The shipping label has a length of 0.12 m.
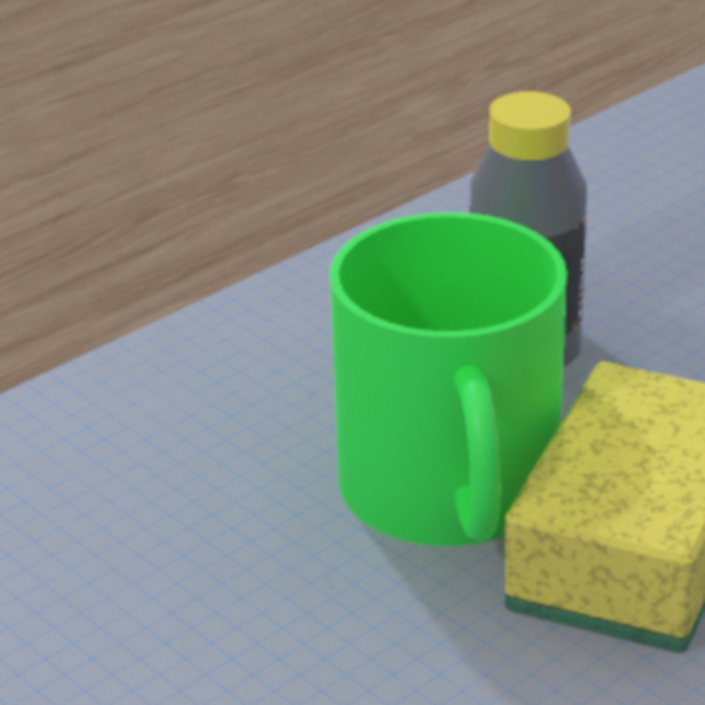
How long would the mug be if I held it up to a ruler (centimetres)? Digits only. 11.9
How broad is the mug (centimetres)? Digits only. 7.8
